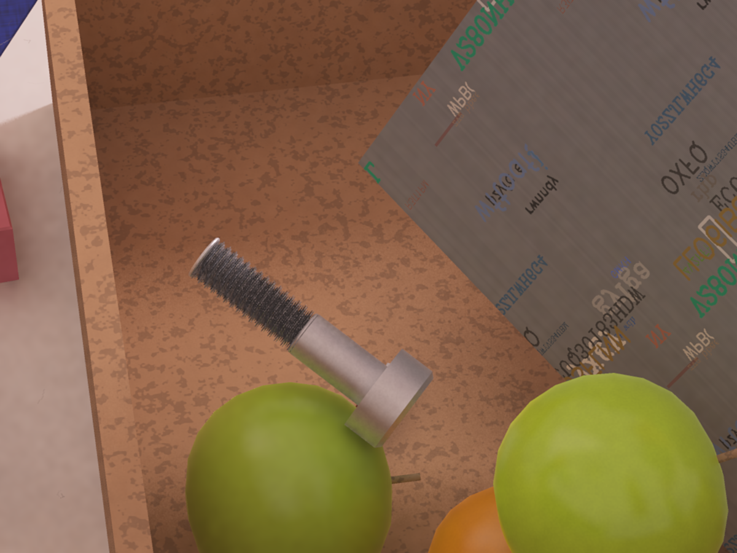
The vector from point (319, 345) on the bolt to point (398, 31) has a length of 25.5 centimeters.
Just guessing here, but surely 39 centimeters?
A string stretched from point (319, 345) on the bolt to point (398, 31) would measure 25.5 centimeters.
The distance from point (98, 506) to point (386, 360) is 12.1 centimeters.
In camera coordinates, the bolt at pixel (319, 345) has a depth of 81 centimeters.
